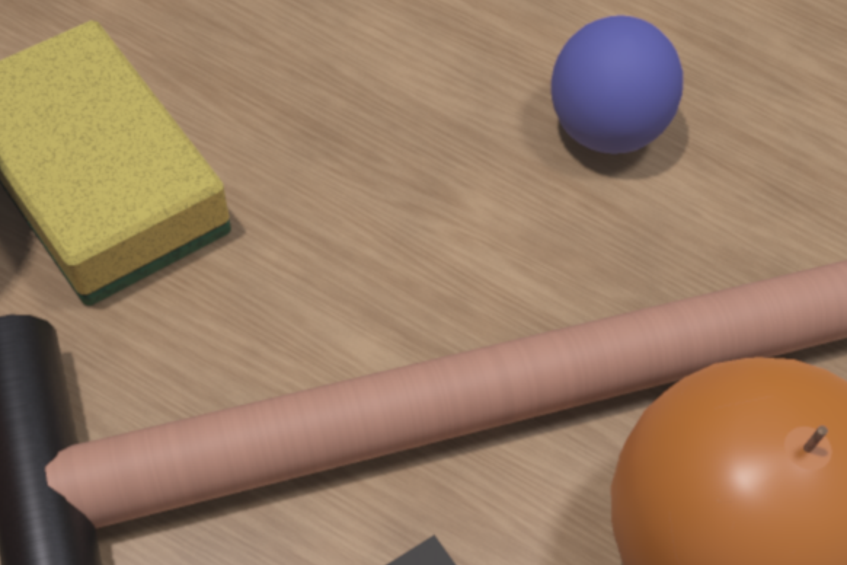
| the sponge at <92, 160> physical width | 6 cm |
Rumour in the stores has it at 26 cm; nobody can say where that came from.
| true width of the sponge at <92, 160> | 6 cm |
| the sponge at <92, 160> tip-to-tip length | 9 cm |
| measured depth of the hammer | 33 cm |
